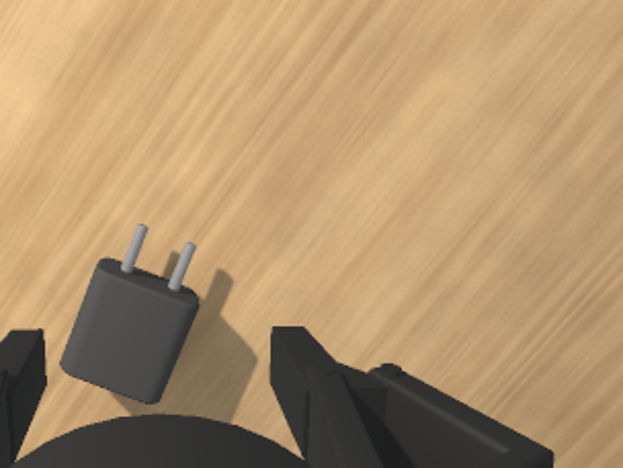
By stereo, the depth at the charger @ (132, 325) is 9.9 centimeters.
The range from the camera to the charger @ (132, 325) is 9.9 centimeters.
